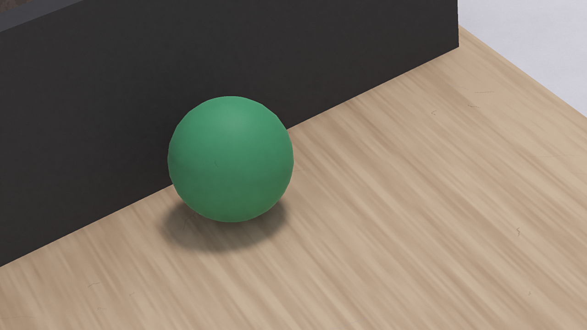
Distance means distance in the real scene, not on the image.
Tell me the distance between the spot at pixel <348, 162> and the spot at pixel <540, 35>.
~118 millimeters
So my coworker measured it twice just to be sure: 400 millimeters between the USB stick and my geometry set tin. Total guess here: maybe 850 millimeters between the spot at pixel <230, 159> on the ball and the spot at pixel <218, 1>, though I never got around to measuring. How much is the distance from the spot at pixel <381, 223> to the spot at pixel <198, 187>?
Roughly 59 millimeters.
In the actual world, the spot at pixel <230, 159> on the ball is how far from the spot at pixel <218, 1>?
About 63 millimeters apart.
